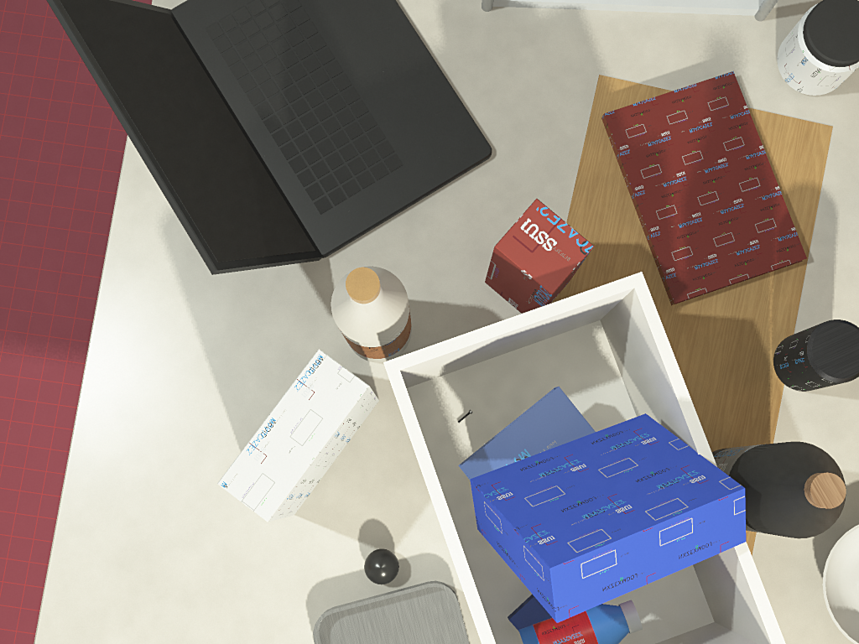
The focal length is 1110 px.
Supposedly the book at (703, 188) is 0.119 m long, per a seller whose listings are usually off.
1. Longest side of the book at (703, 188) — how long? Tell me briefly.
Roughly 0.236 m.
